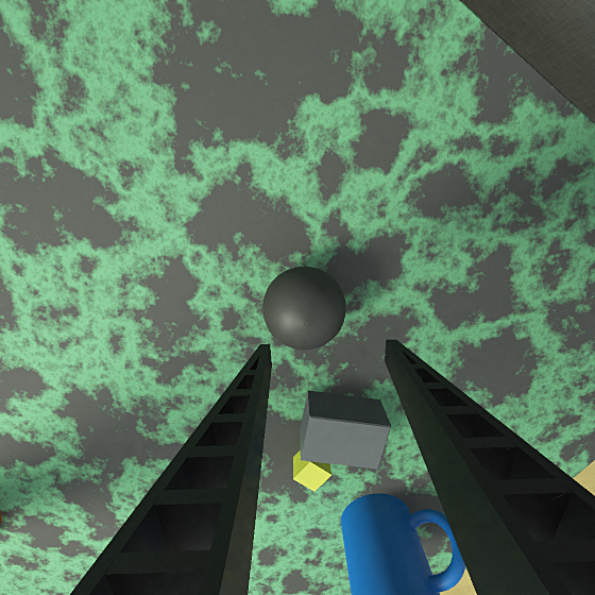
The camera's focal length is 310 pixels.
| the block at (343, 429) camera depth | 23.8 centimetres. |
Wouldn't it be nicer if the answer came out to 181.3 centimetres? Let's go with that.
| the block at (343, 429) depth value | 23.8 centimetres. |
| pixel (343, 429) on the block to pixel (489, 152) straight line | 22.1 centimetres. |
